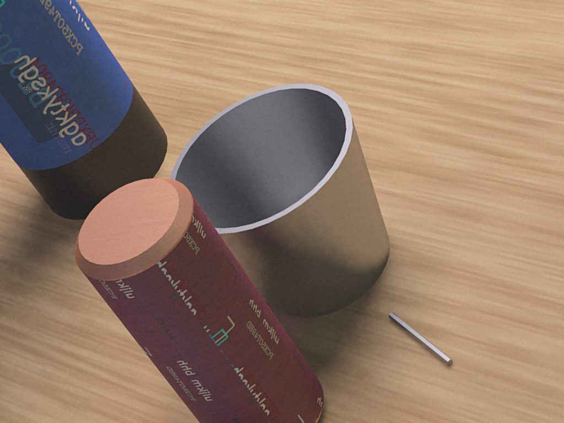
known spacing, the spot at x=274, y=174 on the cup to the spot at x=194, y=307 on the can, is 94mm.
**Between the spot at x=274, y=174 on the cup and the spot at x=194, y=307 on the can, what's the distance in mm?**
94mm

